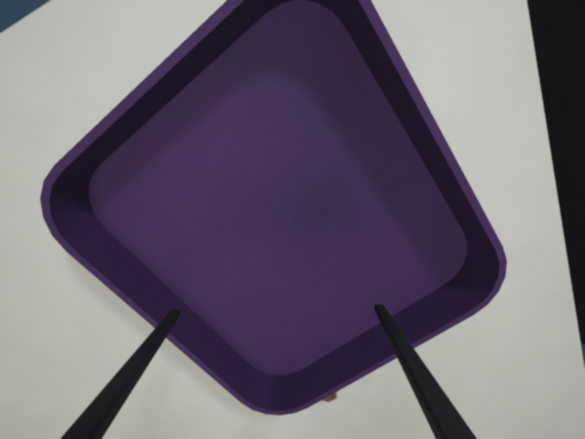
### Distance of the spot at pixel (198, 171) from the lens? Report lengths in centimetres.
Roughly 19.2 centimetres from the viewpoint.

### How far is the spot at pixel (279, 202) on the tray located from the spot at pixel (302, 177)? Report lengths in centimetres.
roughly 2.6 centimetres

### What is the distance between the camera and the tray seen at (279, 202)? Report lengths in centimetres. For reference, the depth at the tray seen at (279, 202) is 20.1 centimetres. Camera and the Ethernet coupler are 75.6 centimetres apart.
The depth is 20.1 centimetres.

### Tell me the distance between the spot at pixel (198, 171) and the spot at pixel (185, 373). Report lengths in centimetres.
19.8 centimetres

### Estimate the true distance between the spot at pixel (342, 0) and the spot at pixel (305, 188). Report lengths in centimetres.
Straight line: 11.1 centimetres.

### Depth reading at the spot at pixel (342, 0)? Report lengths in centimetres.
Depth: 14.4 centimetres.

